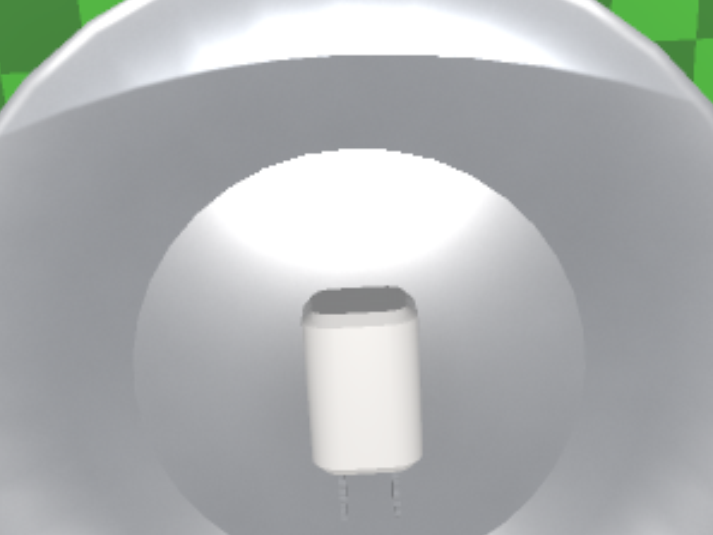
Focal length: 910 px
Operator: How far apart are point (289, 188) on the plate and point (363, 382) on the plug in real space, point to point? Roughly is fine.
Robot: ~5 centimetres
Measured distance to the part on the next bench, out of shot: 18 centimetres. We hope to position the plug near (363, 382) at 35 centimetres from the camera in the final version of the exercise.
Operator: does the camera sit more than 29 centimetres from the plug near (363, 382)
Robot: No
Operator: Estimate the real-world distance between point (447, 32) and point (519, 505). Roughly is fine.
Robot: ~12 centimetres
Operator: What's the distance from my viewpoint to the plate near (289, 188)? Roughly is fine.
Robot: ~21 centimetres
